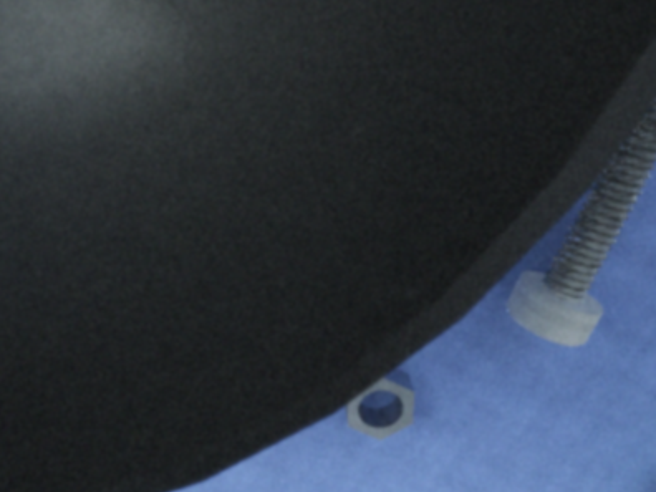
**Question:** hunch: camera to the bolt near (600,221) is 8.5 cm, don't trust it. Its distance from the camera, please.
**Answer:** 12.4 cm

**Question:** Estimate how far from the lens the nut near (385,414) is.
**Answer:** 14.5 cm

